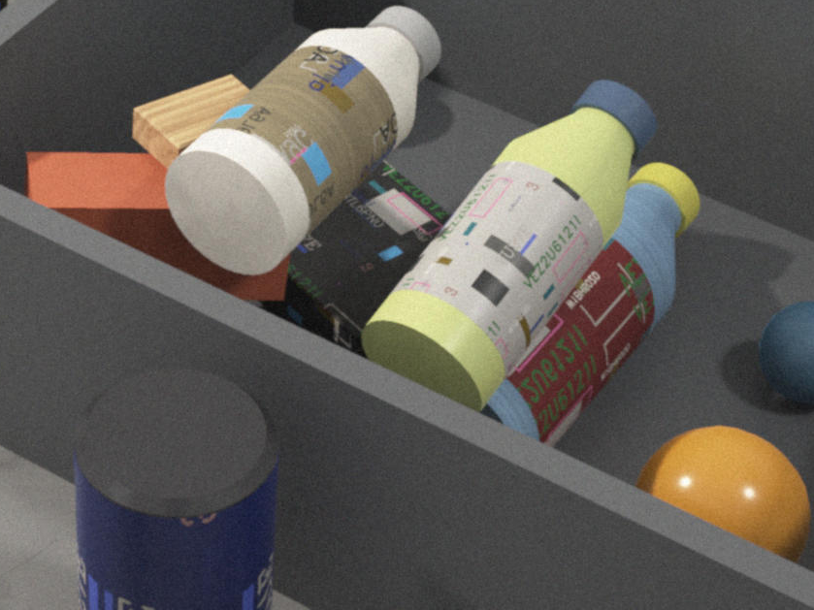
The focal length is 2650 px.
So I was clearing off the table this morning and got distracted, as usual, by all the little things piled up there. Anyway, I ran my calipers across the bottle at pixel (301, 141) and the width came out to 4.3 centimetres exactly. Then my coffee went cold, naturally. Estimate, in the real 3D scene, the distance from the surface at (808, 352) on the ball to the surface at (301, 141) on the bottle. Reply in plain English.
17.8 centimetres
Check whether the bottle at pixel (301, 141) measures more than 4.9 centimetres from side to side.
no
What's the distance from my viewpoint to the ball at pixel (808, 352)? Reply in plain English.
The camera is 83.2 centimetres from the ball at pixel (808, 352).
